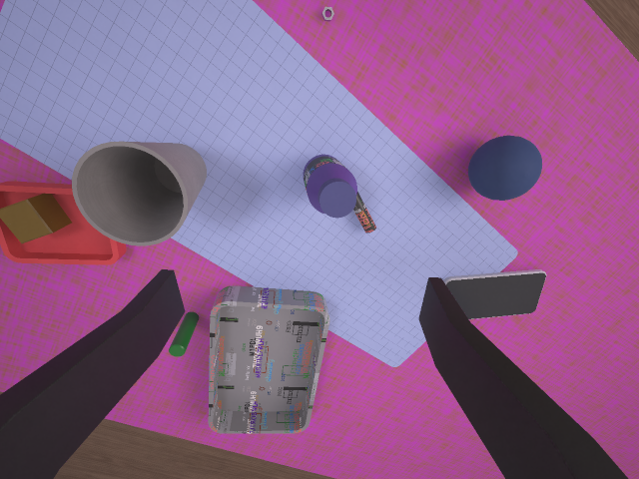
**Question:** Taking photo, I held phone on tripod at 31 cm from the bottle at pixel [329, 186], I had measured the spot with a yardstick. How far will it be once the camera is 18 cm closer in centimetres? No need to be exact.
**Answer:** 13 cm

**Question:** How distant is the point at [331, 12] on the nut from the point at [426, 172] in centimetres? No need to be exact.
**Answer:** Around 24 cm

